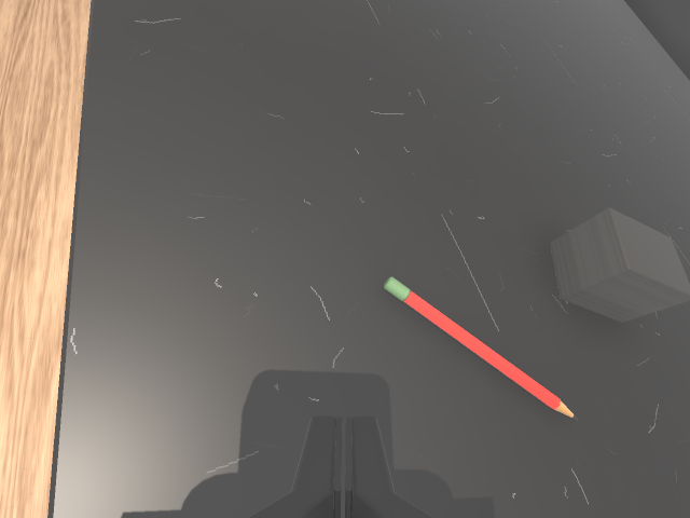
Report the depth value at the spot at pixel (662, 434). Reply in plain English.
The z-distance from the camera to the spot at pixel (662, 434) is 27.3 cm.

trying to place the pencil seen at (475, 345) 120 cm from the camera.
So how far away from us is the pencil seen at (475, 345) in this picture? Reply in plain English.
Seen from the camera, the pencil seen at (475, 345) lies at a depth of 23.2 cm.

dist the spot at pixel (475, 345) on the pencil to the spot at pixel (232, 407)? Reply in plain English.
The spot at pixel (475, 345) on the pencil and the spot at pixel (232, 407) are 14.4 cm apart.

